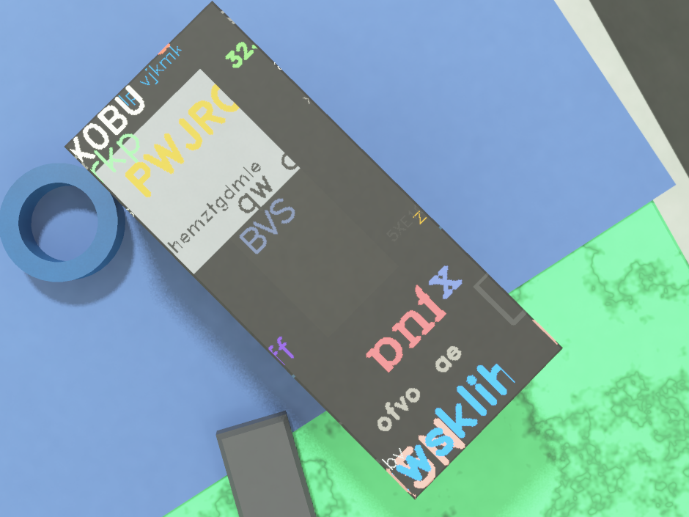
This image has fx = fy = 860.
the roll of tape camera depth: 34.9 centimeters
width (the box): 6.6 centimeters
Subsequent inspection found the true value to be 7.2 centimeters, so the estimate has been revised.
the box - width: 7.2 centimeters
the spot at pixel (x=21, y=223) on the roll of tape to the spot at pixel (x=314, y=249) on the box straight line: 15.1 centimeters
